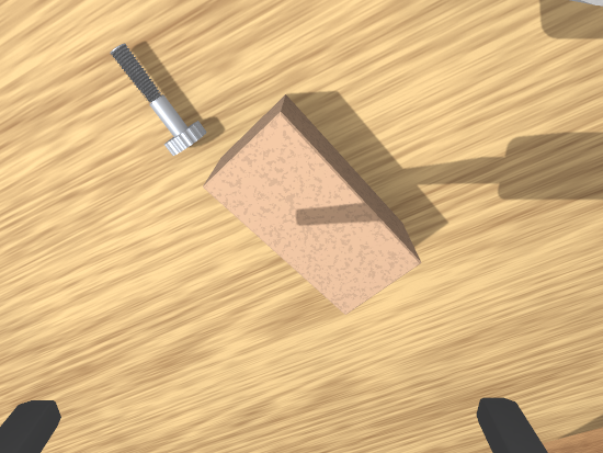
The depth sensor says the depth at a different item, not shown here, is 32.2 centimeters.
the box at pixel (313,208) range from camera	16.2 centimeters
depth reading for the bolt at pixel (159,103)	17 centimeters
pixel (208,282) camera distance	23 centimeters
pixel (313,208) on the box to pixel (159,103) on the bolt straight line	8.2 centimeters
